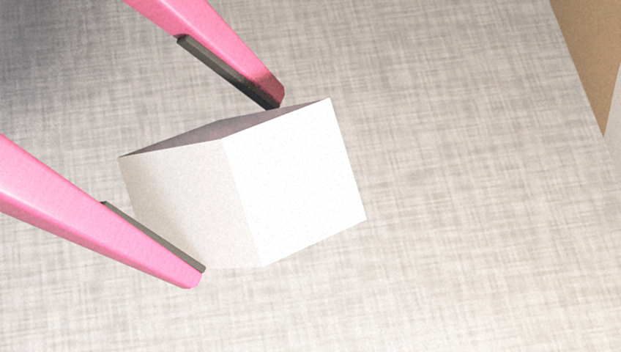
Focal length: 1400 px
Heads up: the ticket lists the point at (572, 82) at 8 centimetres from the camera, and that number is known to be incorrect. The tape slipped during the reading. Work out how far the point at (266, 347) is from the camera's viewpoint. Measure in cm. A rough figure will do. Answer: 64 centimetres
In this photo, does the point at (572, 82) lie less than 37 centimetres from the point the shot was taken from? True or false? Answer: false
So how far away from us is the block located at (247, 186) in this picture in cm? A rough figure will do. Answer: 38 centimetres
